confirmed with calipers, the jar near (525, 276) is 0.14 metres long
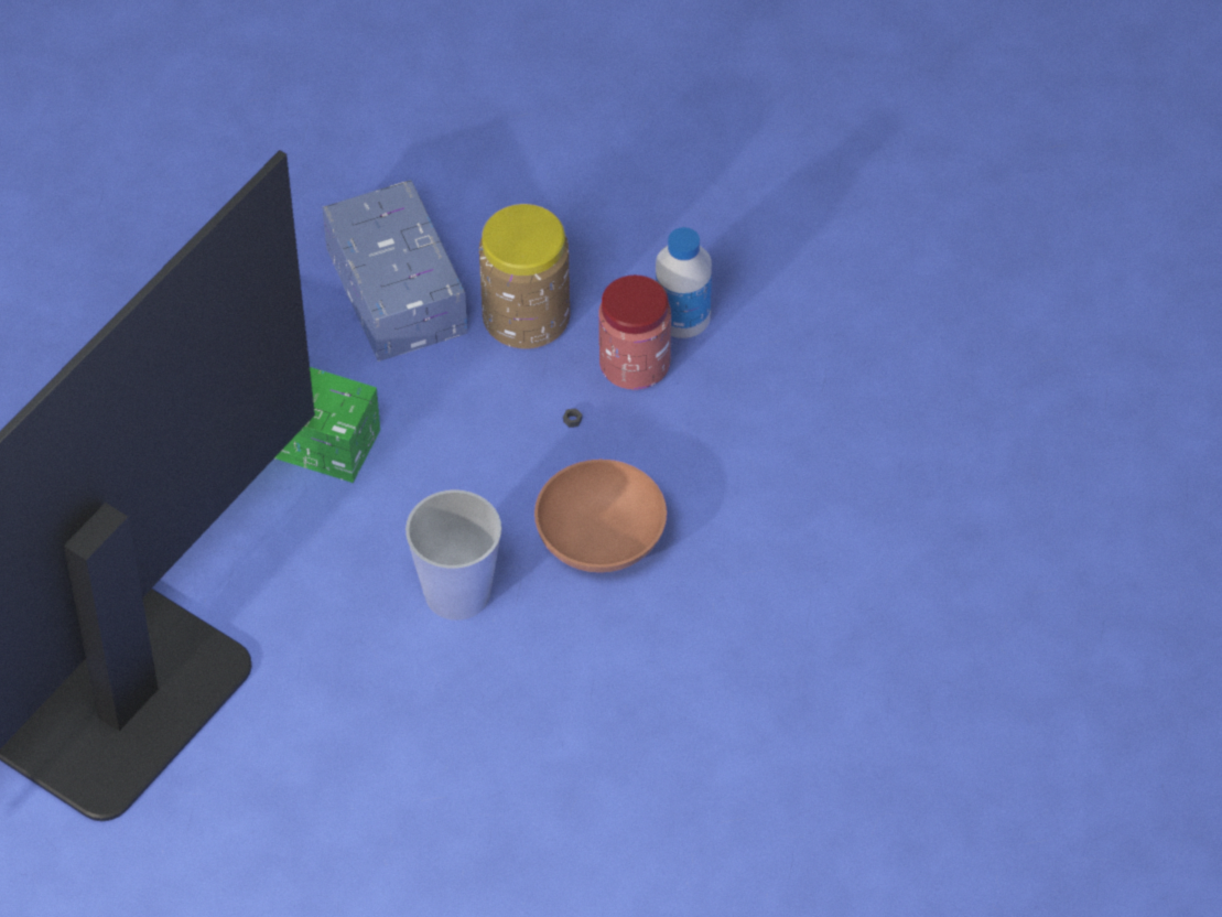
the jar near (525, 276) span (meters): 0.14
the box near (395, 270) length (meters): 0.16
